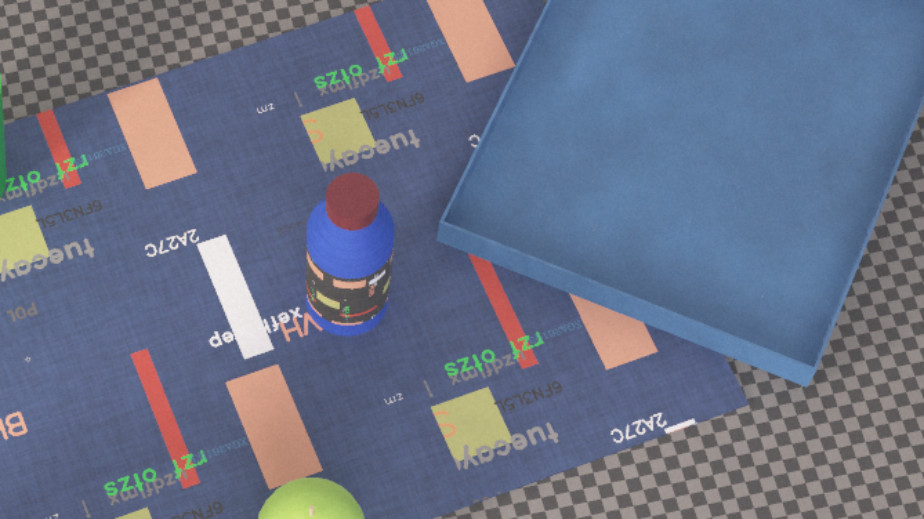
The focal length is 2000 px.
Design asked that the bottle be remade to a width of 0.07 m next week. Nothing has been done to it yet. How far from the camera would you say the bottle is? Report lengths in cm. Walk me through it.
True span ≈ 4.9 cm
Edges: (307, 253), (391, 253)
Span in the image = 391 − 307 = 84 px
Depth = focal length × true span ÷ span in the image = 2000 × 4.9 ÷ 84 = 116.7 cm
